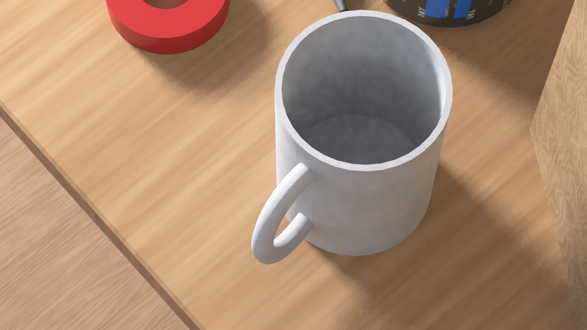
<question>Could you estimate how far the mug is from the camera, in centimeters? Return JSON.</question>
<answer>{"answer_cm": 78.8}</answer>
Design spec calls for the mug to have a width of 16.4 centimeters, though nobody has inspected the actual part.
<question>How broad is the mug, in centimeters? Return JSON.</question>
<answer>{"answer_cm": 7.4}</answer>
